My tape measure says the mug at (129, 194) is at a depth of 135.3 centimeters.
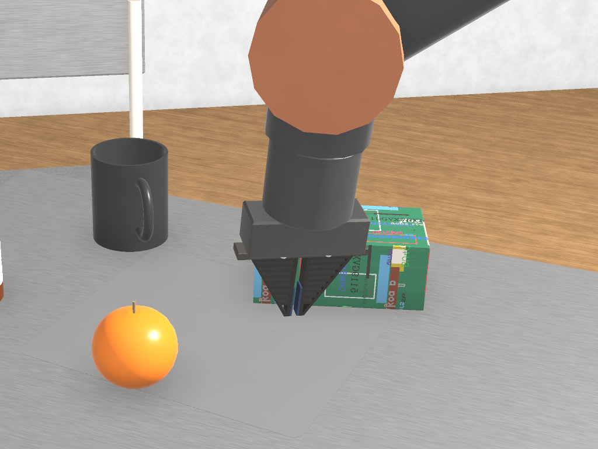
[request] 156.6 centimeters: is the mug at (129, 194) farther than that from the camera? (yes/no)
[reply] no
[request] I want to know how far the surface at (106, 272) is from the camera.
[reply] The scene depth at the surface at (106, 272) is 133.6 centimeters.
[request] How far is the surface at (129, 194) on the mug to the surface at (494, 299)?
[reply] The distance from the surface at (129, 194) on the mug to the surface at (494, 299) is 45.7 centimeters.
